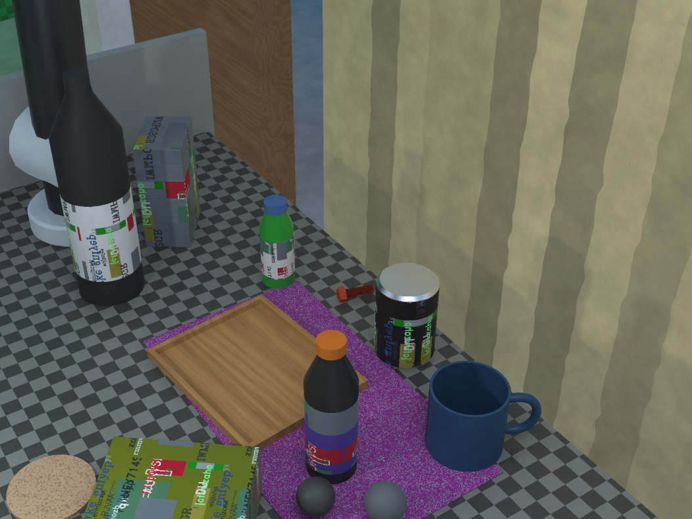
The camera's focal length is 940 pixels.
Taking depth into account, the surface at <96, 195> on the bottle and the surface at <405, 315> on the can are 40 centimeters apart.
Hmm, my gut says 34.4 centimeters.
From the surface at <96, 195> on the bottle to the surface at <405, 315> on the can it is 40 centimeters.
